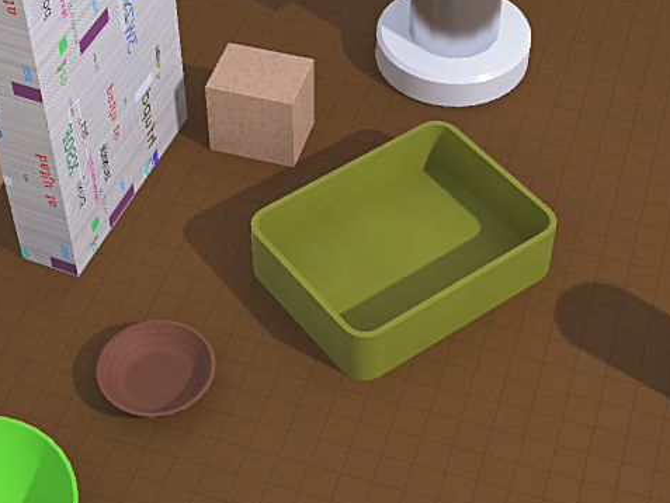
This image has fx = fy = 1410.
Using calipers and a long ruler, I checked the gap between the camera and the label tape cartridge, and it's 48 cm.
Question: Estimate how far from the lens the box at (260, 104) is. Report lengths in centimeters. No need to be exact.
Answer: 117 cm

